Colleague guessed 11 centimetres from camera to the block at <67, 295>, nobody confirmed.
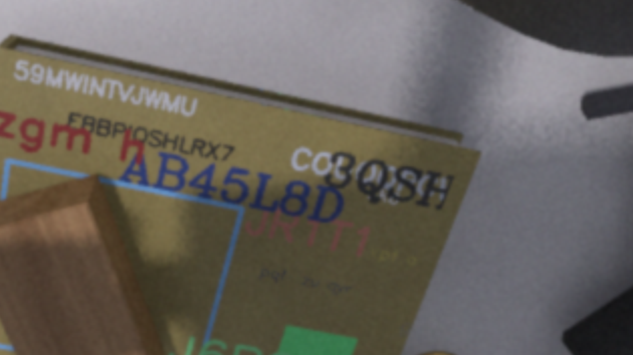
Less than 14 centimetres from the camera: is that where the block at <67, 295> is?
no
